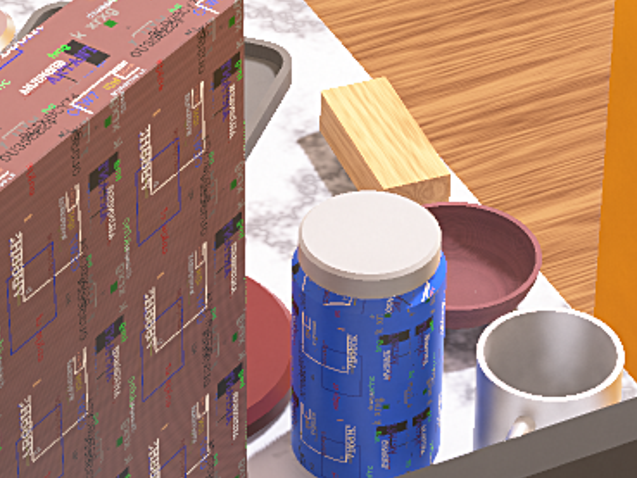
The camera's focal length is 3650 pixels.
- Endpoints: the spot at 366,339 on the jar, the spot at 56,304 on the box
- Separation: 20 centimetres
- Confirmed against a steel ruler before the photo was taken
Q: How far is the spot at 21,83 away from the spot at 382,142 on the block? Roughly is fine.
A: 40 centimetres.
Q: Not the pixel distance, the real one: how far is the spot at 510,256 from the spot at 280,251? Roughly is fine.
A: 10 centimetres.
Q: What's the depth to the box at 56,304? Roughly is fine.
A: 125 centimetres.
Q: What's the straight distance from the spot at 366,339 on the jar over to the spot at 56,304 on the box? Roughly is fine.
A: 20 centimetres.
